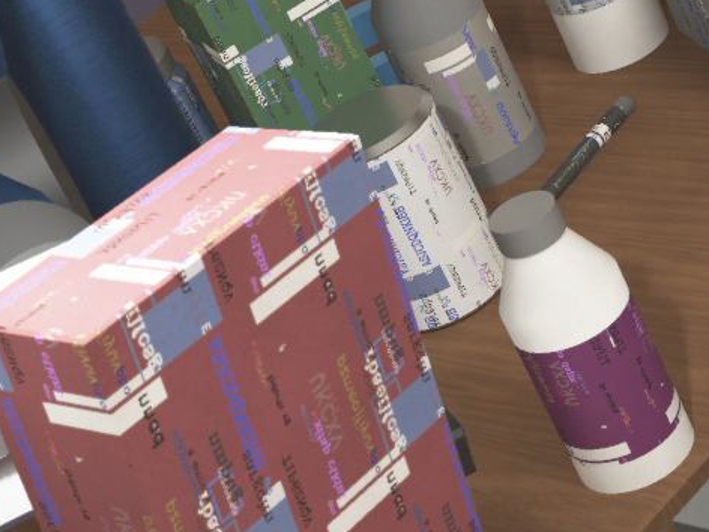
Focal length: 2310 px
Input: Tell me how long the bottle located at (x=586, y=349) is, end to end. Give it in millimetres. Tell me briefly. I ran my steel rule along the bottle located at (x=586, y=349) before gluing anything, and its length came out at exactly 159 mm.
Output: 159 mm end to end.
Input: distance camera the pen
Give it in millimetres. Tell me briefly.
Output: 1446 mm.
